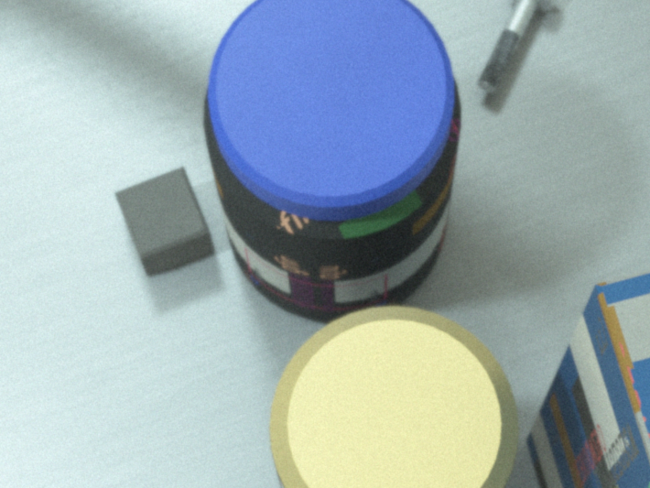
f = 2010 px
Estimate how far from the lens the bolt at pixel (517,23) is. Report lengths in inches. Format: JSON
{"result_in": 22.8}

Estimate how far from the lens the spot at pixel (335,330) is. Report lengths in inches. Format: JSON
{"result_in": 17}

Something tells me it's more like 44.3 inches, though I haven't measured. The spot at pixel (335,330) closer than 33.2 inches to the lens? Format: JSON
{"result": true}

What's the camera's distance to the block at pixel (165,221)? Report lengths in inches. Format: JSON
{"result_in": 21.9}

